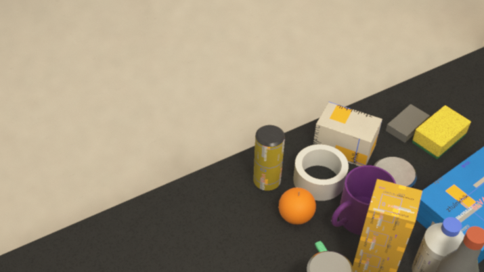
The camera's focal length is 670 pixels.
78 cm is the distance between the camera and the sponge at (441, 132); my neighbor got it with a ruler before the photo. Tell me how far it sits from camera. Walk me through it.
Distance = 78.0 cm (as stated)
Answer: 78.0 cm
